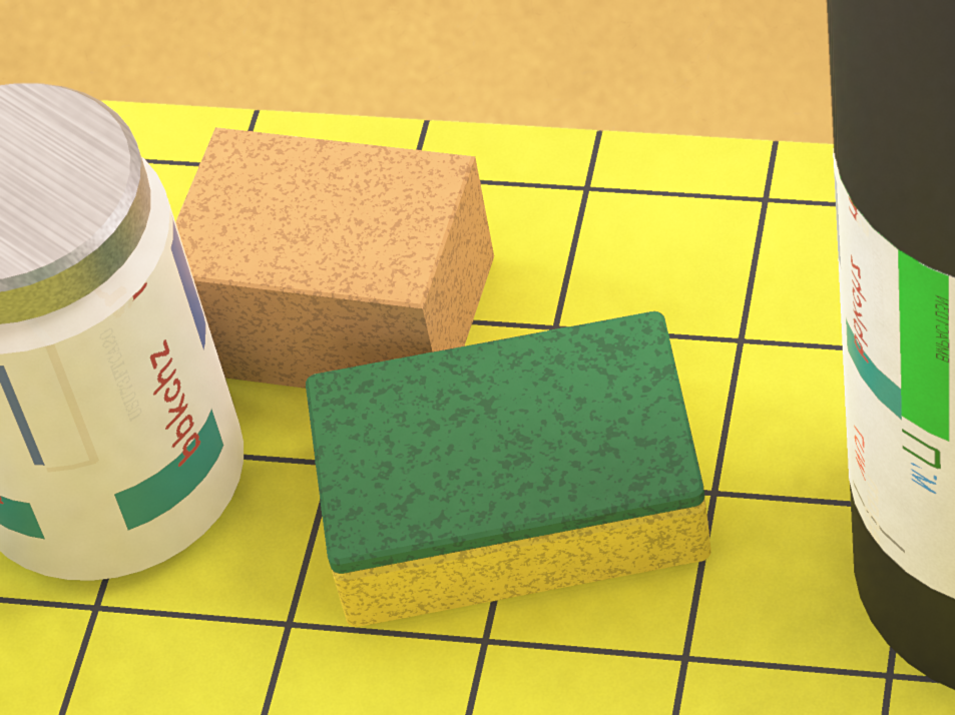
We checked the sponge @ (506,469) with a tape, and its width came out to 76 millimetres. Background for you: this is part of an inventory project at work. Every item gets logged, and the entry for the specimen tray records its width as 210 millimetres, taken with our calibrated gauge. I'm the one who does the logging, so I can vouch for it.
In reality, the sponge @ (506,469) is 76 millimetres wide.
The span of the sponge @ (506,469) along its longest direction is 107 millimetres.
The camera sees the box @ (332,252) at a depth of 869 millimetres.
